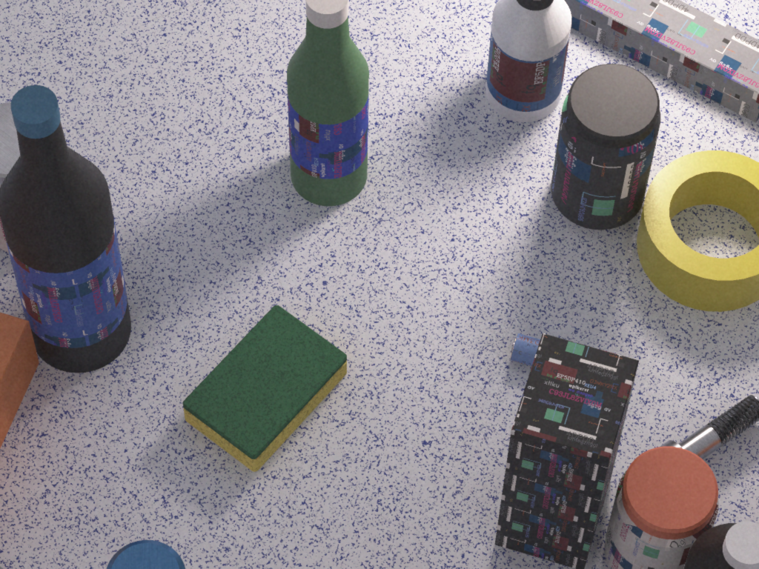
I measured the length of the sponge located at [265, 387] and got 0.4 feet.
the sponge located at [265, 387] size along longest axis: 0.4 feet
